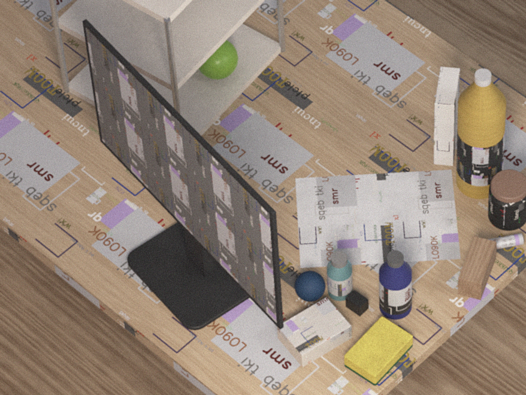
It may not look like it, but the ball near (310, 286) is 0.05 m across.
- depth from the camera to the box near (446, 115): 4.47 m.
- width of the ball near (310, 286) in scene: 0.05 m.
